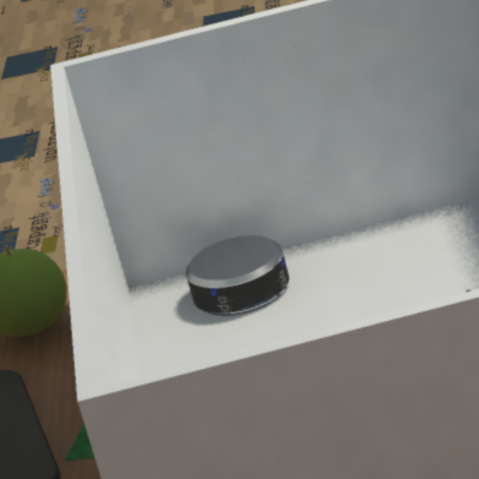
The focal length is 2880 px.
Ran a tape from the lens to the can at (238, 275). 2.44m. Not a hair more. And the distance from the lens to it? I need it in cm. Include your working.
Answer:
Depth = 244.0 cm (from the question)
There's nothing to calculate: the depth is 244.0 cm.
